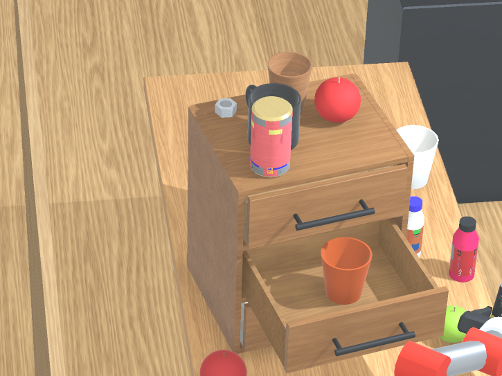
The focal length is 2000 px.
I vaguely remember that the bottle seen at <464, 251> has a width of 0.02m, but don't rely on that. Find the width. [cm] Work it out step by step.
Depth ~ 360.4 cm
Opposite edges: (451, 247), (477, 250)
Size in the image = sqrt((477 - 451)**2 + (250 - 247)**2) = 26 px
Actual size = depth * size in the image / focal length = 360.4 * 26 / 2000 = 4.7 cm
